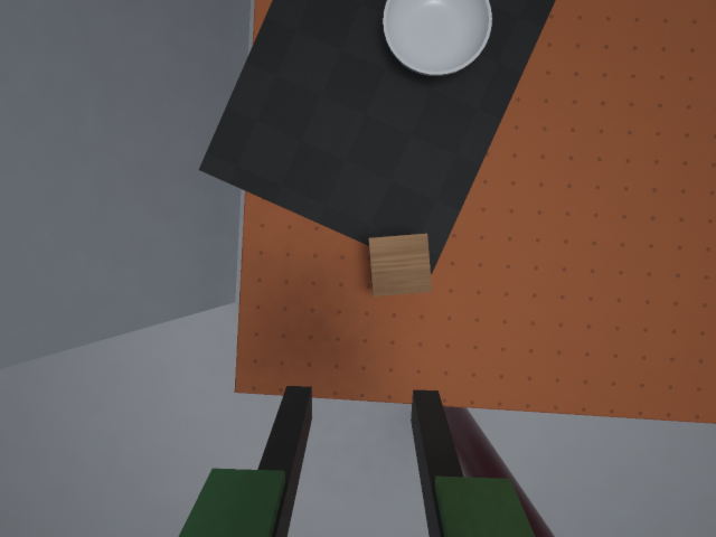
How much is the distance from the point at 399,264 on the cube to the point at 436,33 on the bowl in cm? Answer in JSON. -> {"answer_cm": 25}
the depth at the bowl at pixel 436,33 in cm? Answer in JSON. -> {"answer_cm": 40.4}
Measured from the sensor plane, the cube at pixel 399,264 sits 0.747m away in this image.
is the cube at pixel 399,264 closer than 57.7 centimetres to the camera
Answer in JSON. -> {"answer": false}
